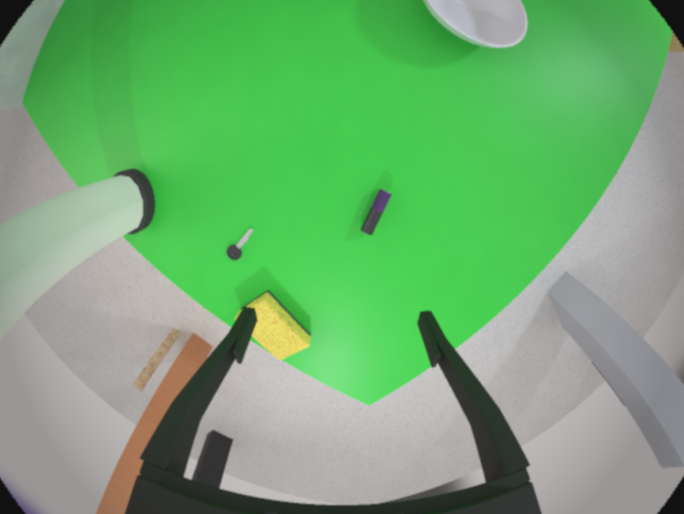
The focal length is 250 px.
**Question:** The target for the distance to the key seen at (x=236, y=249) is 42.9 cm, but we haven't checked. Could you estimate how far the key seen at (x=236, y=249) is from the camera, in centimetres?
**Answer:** Around 28.6 centimetres.

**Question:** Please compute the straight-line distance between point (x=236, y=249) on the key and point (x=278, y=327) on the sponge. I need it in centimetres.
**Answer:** Somewhere around 11.2 centimetres.

